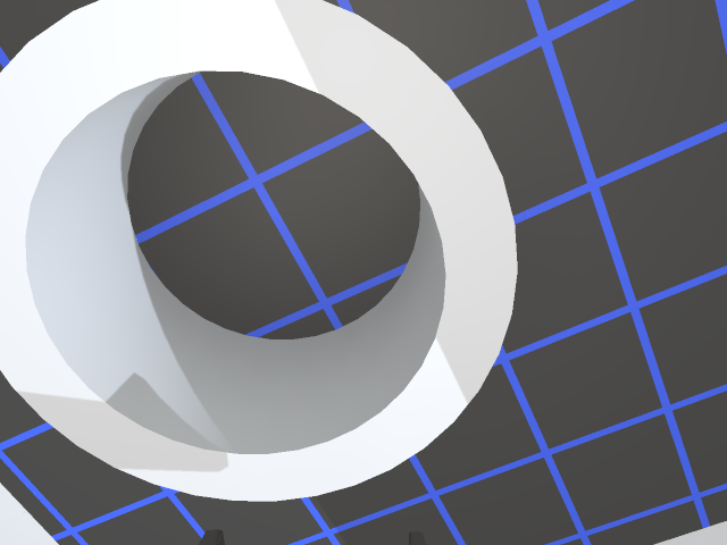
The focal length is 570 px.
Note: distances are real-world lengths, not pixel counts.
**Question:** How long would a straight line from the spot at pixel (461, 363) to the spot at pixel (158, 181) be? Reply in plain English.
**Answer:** It comes to 89 millimeters.

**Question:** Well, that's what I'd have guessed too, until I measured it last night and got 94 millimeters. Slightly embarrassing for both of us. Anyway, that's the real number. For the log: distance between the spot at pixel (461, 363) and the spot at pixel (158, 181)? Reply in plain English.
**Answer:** It comes to 94 millimeters.

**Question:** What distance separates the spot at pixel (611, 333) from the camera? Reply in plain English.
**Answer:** 172 millimeters from the camera.

